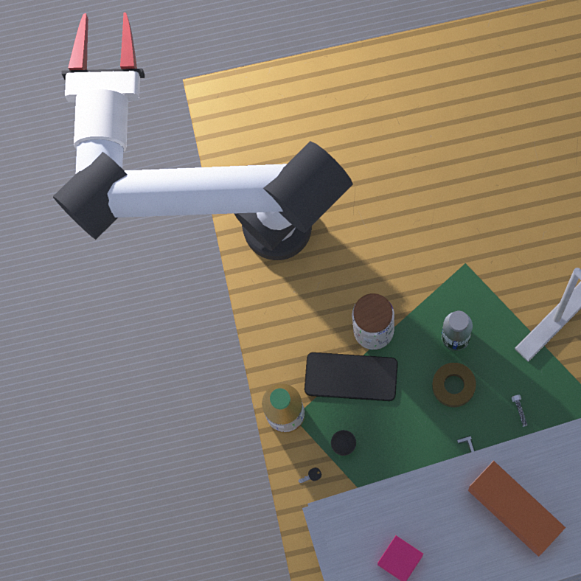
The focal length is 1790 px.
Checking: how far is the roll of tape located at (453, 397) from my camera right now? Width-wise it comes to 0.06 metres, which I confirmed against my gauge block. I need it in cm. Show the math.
Physical size = 6.0 cm (given)
Edge pixels: (432, 384), (475, 384)
Size in the image = 475 - 432 = 43 px
Depth = focal length * physical size / size in the image = 1790 * 6.0 / 43 = 249.8 cm
